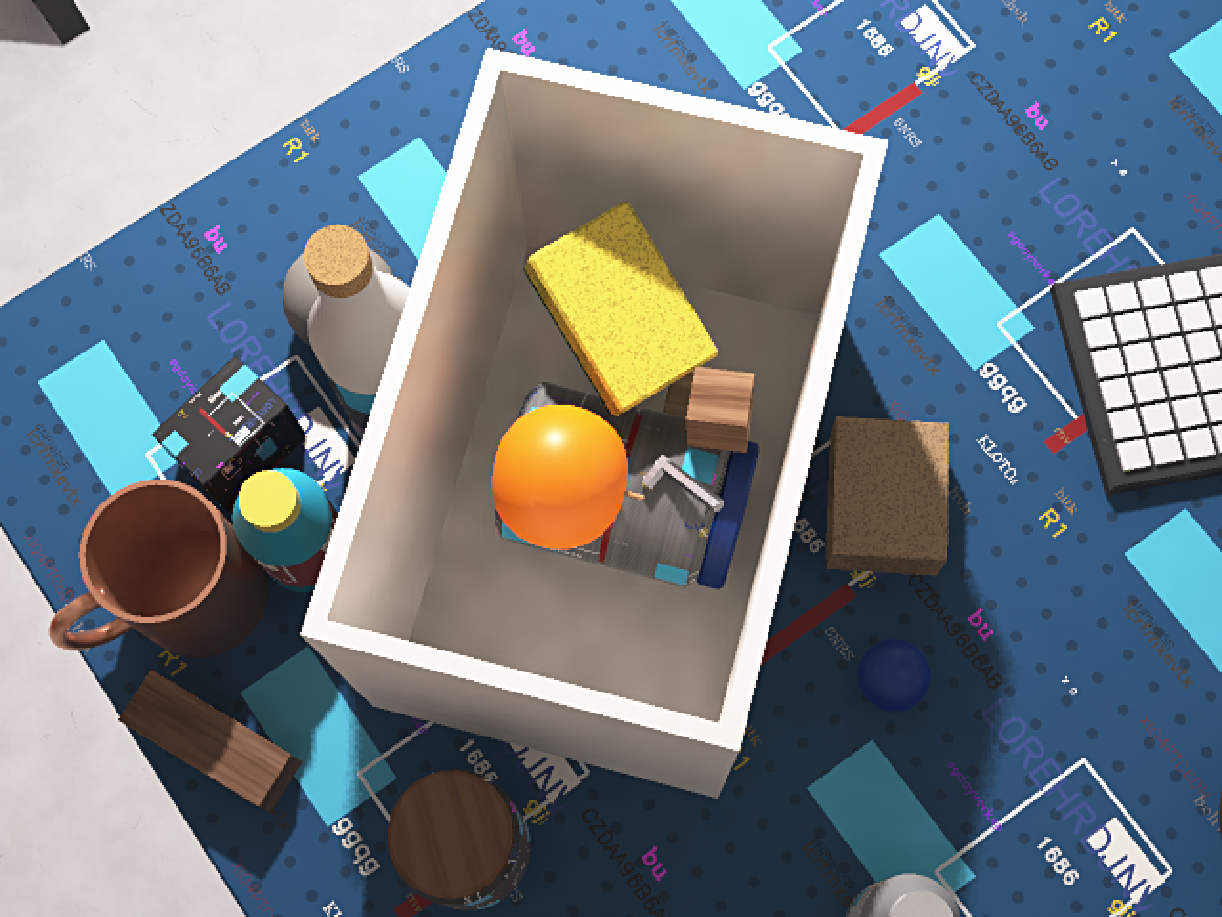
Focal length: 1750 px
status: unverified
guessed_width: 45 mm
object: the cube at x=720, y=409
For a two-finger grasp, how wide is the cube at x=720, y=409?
31 mm.
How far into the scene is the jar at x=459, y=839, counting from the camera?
857 mm.
